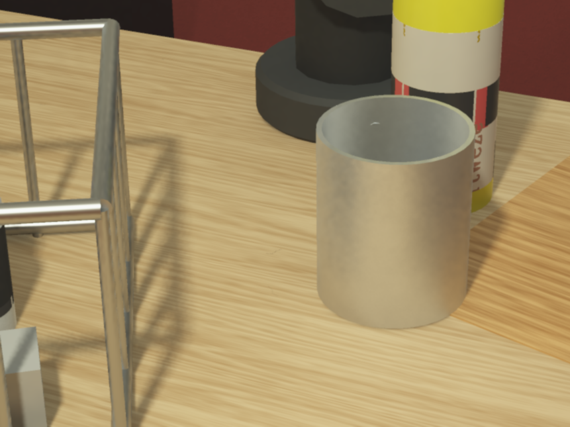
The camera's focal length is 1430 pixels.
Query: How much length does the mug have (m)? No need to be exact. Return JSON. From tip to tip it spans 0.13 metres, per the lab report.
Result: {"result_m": 0.13}
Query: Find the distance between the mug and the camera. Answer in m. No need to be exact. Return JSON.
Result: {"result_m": 0.74}
